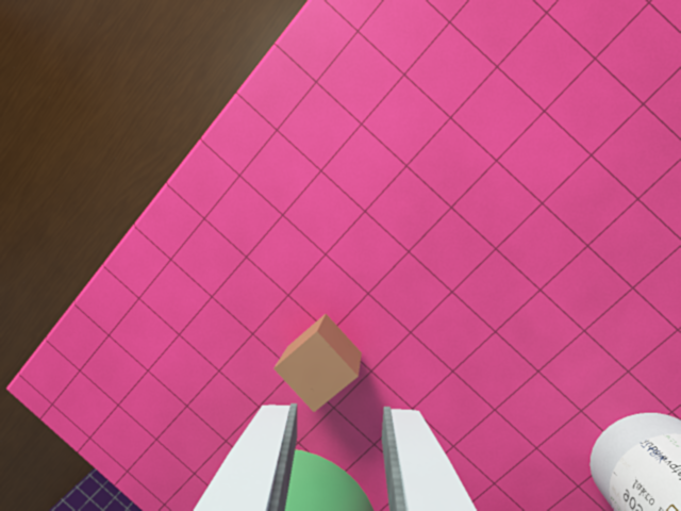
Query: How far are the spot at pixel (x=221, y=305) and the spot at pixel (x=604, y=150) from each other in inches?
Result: about 6.7 inches
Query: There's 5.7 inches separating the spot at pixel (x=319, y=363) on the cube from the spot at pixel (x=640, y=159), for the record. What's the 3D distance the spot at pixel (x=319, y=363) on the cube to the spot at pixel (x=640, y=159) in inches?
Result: 5.7 inches
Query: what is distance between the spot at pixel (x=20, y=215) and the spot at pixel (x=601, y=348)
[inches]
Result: about 55.2 inches
